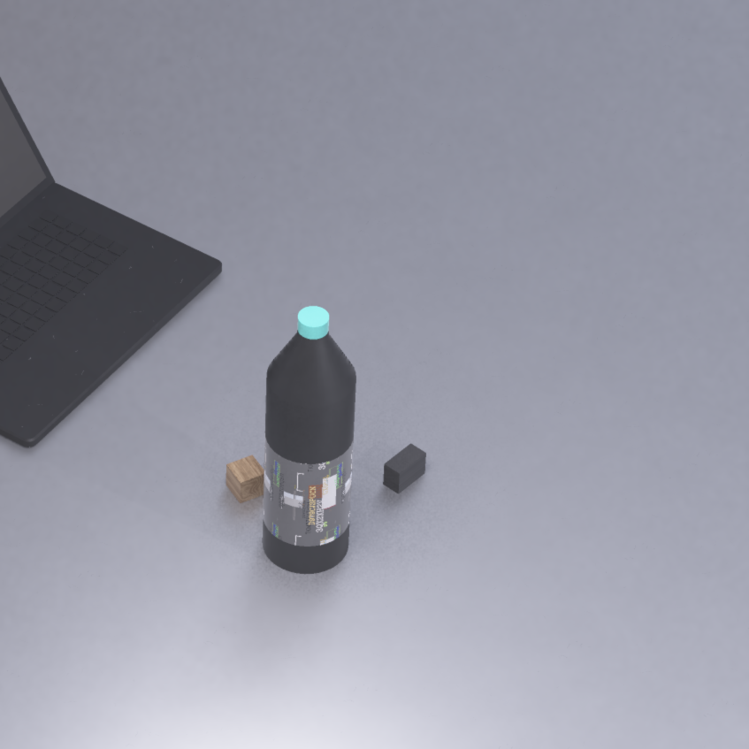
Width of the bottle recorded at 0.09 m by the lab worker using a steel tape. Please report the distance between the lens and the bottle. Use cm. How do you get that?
True span ~ 9.0 cm (your figure)
Edge pixels: (264, 438), (353, 441)
Span in pixels = sqrt((353 - 264)**2 + (441 - 438)**2) = 89 px
Focal length ~ 3970 px
Depth = focal length * true span / span in pixels = 3970 * 9.0 / 89 = 401.5 cm
